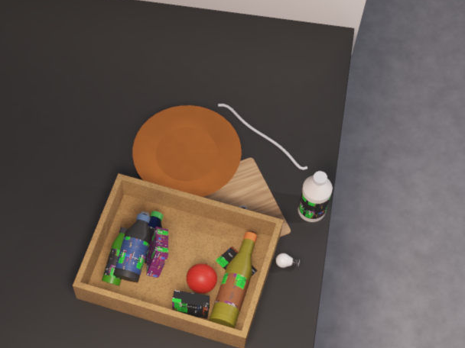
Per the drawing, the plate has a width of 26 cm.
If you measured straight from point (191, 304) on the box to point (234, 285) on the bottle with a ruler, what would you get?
11 cm
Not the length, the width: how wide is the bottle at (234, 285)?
6 cm
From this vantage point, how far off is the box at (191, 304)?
193 cm
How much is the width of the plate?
26 cm
